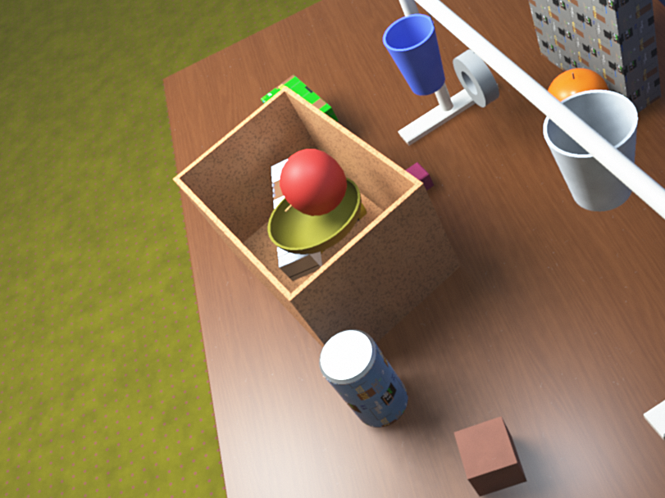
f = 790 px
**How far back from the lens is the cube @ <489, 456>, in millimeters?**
Approx. 806 millimetres

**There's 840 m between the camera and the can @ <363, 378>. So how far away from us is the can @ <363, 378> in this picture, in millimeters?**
840 m can't be right. It looks like about 841 millimetres.

